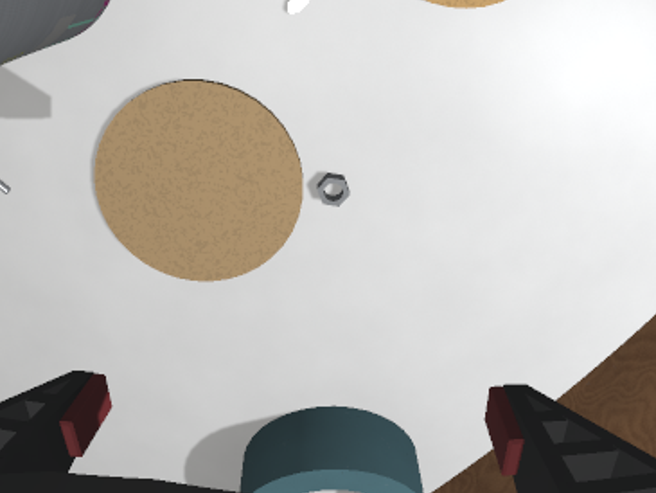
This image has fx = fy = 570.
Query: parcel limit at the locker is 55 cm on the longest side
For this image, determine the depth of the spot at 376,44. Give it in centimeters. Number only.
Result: 22.7
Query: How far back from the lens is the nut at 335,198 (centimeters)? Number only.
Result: 25.5
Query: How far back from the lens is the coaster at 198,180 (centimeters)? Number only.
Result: 25
